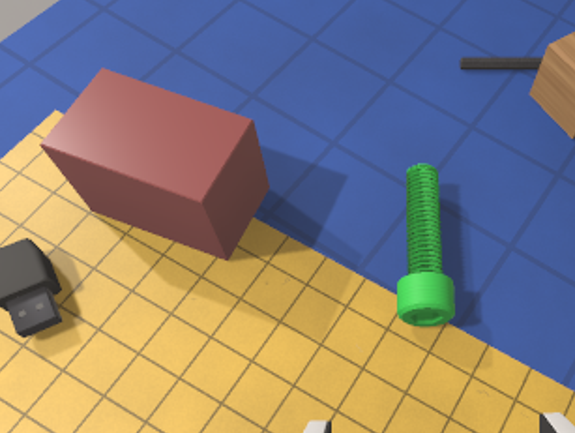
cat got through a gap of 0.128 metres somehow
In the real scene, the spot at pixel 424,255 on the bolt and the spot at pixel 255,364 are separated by 0.065 metres, point to point.
